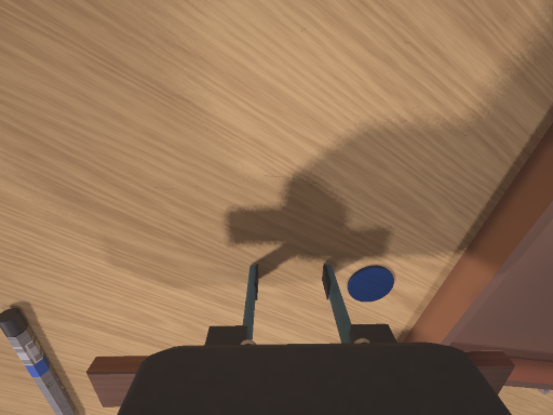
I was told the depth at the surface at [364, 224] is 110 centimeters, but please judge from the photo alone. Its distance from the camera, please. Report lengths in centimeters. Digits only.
12.8
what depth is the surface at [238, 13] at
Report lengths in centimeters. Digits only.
8.6
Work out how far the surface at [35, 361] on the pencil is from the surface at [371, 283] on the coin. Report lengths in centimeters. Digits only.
19.9
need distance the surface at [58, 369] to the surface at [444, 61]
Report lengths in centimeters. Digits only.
26.7
